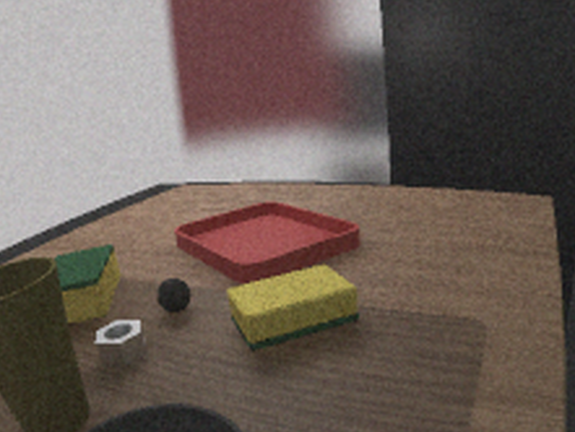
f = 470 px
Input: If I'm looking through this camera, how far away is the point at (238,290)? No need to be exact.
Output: 0.38 m
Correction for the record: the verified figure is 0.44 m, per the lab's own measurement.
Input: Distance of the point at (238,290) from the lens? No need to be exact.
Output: 0.44 m
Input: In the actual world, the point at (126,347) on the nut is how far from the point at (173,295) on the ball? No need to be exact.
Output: 0.09 m
